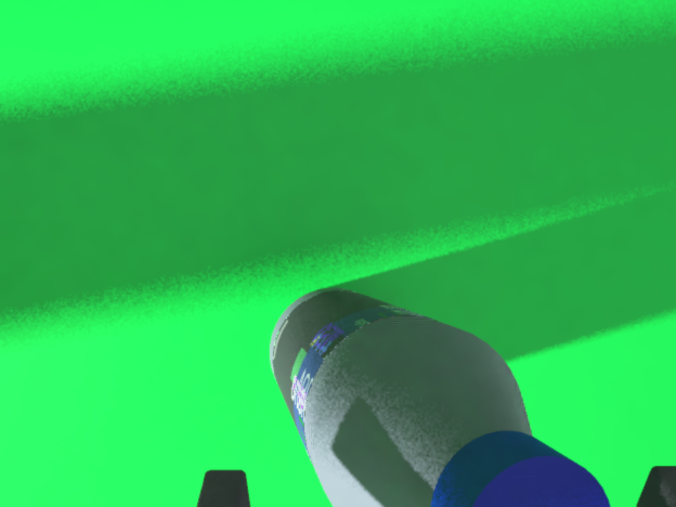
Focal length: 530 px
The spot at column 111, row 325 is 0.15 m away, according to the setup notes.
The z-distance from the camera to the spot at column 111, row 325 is 0.15 m.
